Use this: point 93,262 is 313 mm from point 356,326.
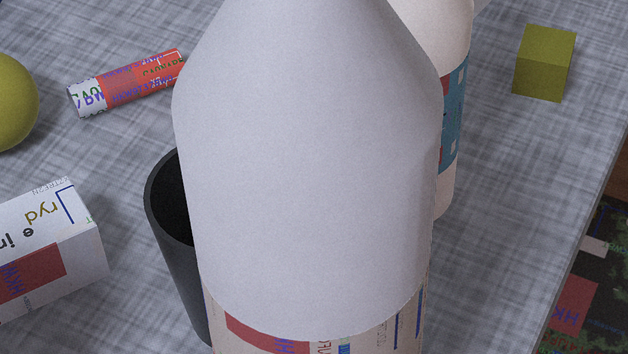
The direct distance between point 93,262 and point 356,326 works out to 313 mm.
